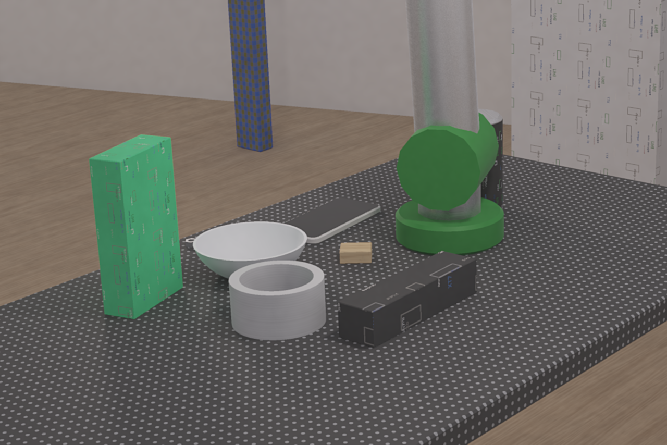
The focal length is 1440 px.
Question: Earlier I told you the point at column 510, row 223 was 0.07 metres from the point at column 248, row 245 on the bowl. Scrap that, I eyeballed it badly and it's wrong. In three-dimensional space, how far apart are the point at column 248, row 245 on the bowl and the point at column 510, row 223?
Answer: 0.32 metres

